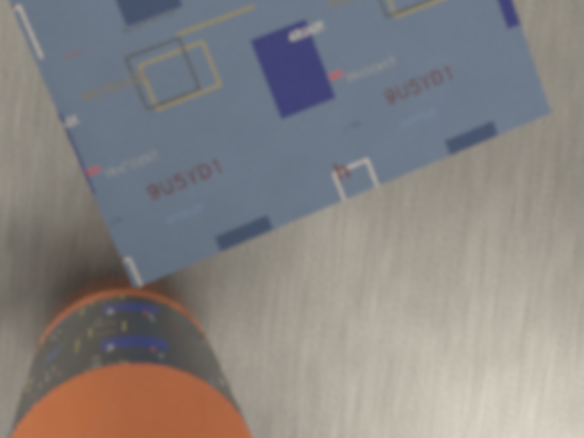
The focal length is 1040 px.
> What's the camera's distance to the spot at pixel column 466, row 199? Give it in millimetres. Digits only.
388
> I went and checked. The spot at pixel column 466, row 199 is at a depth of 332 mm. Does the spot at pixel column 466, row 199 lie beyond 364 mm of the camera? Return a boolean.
False
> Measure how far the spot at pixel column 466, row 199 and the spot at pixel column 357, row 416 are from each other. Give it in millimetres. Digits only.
78
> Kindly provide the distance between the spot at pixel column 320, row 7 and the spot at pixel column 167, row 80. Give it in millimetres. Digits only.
50
